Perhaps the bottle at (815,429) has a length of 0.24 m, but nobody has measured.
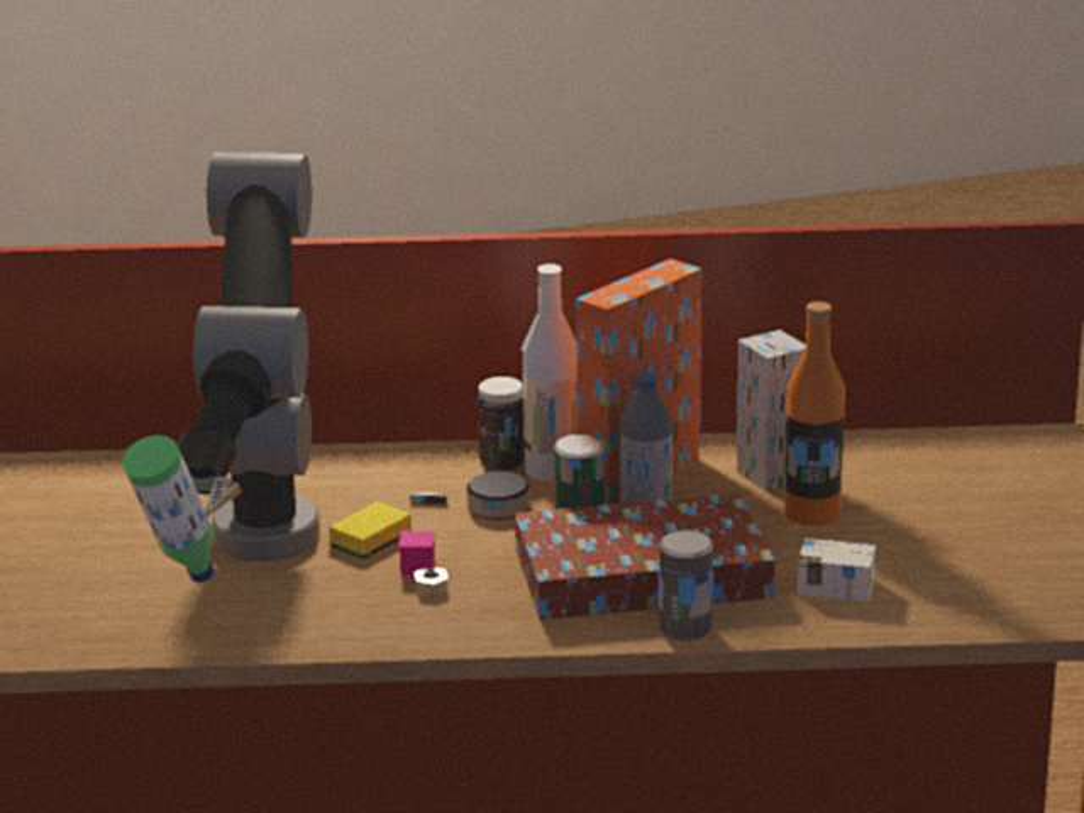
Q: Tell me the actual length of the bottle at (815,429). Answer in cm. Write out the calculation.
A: Depth: about 337.4 cm
Edges: (812, 526), (818, 302)
Apparent size = sqrt((818 - 812)^2 + (526 - 302)^2) = 224 px
Focal length: about 2570 px
Actual size = depth * apparent size / focal length = 337.4 * 224 / 2570 = 29.4 cm
